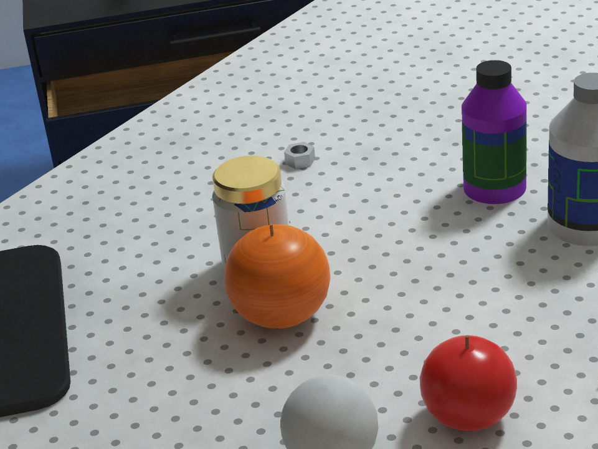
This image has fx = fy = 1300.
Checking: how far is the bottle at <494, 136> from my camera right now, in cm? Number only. 112.1
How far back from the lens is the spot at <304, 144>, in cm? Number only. 125.2
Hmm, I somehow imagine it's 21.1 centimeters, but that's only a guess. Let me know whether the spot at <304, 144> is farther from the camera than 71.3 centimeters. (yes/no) Yes.
